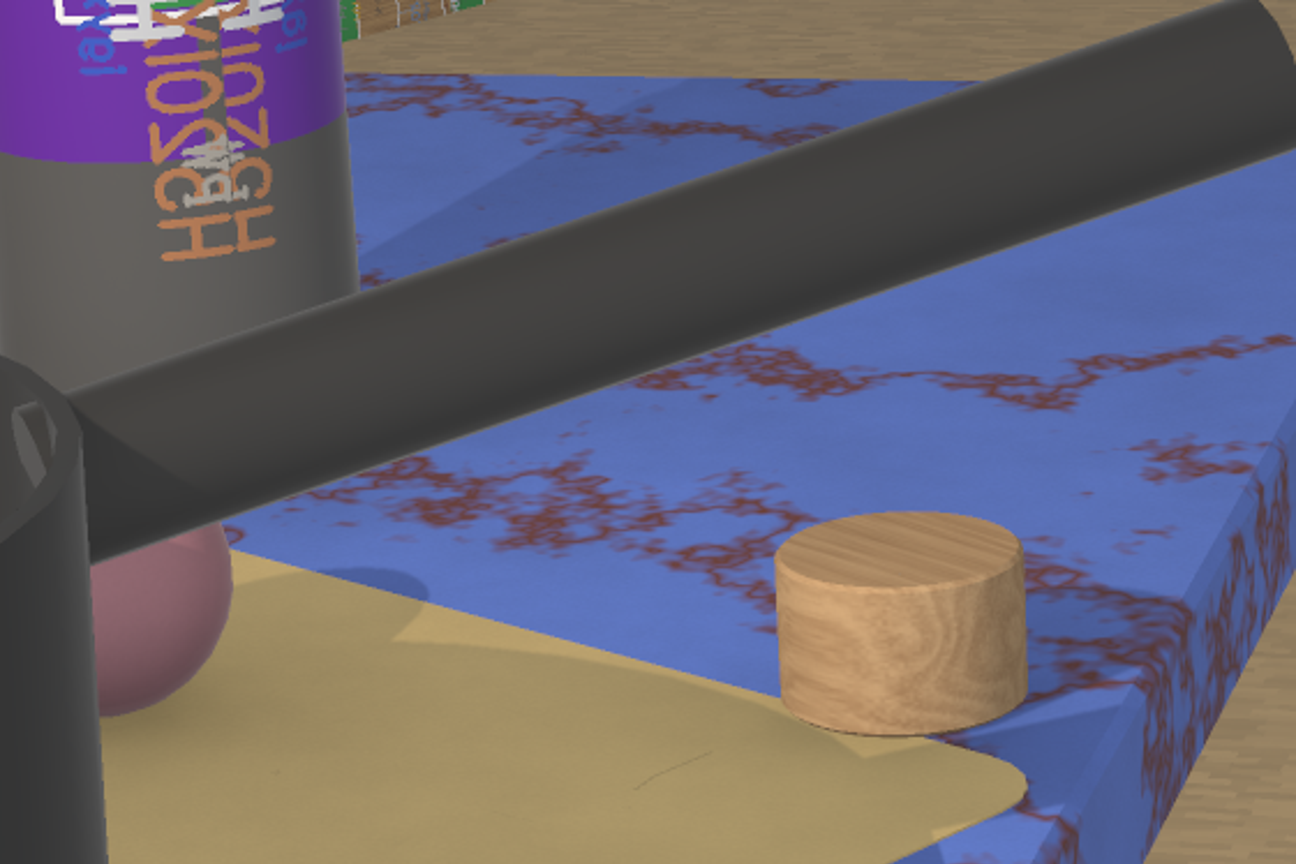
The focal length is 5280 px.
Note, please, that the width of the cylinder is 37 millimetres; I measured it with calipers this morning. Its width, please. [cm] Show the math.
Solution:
Physical size = 3.7 cm, as given
So the width is 3.7 cm.
